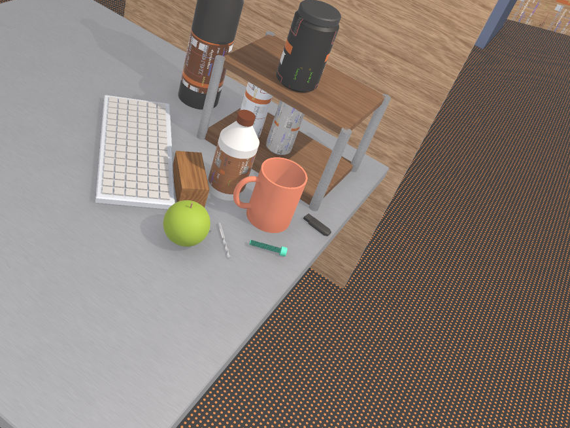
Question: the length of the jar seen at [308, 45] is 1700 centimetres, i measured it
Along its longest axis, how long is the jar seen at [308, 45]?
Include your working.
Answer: 1700 centimetres can't be right, so I'll go by the picture.
Distance ≈ 104.6 cm
Endpoints: (294, 90), (322, 2)
Size in the image = √((322 − 294)² + (90 − 2)²) = 92 px
Focal length ≈ 610 px
Real size = distance × size in the image ÷ focal length = 104.6 × 92 ÷ 610 = 15.8 cm
